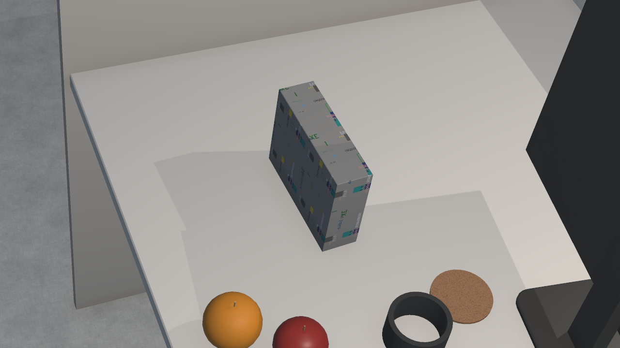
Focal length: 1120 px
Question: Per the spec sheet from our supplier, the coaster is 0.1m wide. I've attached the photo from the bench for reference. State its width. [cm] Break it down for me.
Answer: Actual size ≈ 10.0 cm (your figure)
There's nothing to calculate: the width is 10.0 cm.
